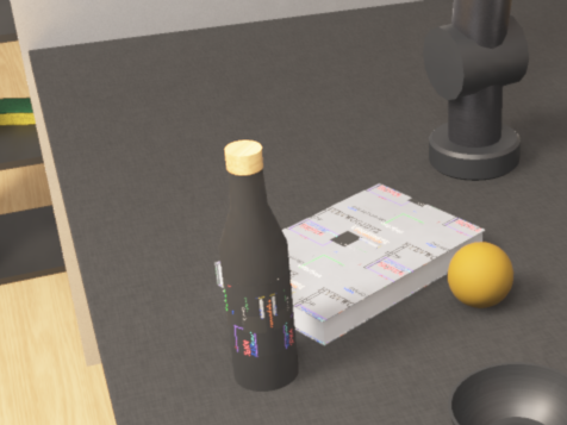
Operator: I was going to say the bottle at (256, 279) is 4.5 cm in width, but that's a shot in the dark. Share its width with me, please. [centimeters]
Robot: It measures about 5.8 cm.
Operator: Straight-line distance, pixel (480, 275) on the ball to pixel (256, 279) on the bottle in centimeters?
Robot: roughly 24 cm
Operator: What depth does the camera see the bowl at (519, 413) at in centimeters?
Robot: Somewhere near 101.5 cm.
